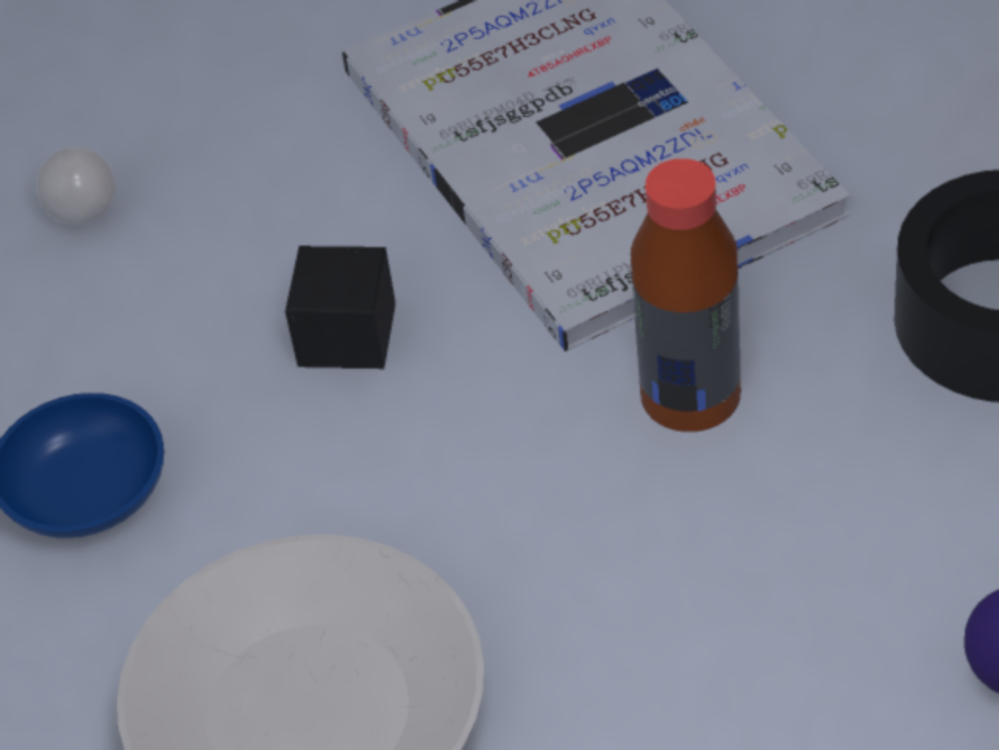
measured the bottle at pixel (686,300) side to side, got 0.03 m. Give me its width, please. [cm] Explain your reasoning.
Physical size = 3.0 cm, as given
No estimate is needed, so the answer is 3.0 cm.
